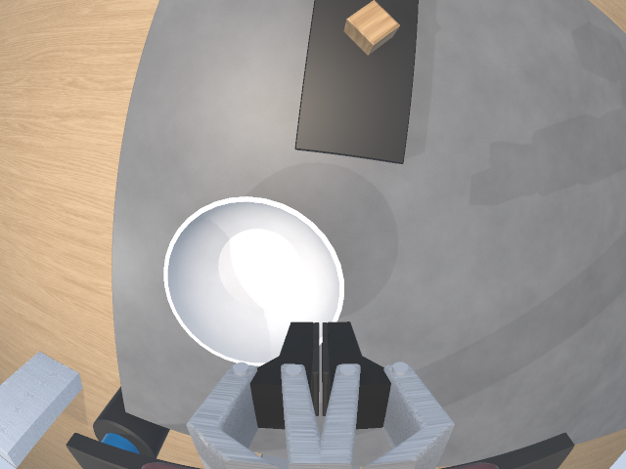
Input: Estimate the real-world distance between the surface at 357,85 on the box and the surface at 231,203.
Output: 4.2in
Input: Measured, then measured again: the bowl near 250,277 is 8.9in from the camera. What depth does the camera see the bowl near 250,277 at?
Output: 8.9in
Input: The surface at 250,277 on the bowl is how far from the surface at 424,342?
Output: 6.1in
